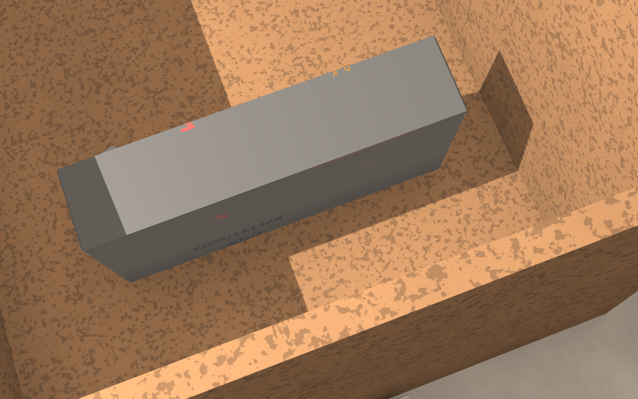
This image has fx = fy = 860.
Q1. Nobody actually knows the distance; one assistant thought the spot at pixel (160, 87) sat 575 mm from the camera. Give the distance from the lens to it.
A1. roughly 484 mm

